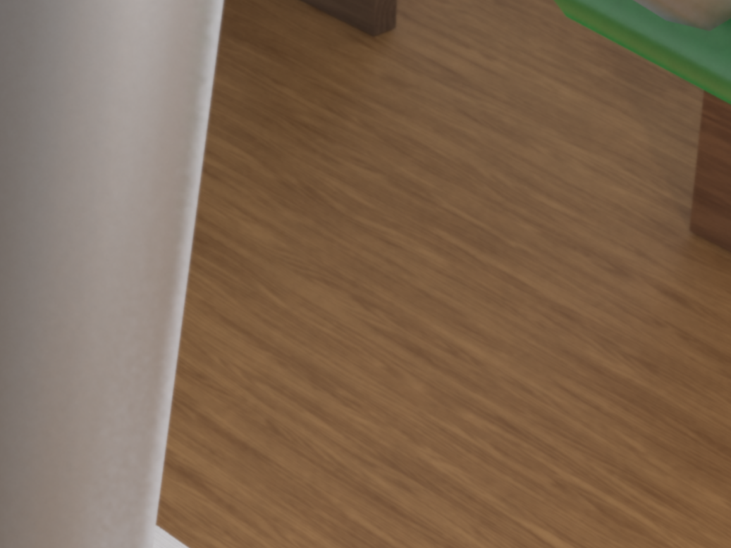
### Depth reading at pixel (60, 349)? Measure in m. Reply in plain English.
Pixel (60, 349) sits 0.483 m from the camera.

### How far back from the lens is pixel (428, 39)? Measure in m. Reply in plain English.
Pixel (428, 39) has a depth from the camera of 3.128 m.

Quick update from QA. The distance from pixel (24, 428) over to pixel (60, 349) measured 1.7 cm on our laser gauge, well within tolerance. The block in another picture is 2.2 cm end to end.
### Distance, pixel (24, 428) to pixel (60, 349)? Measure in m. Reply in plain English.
The segment joining pixel (24, 428) and pixel (60, 349) has a length of 0.017 m.

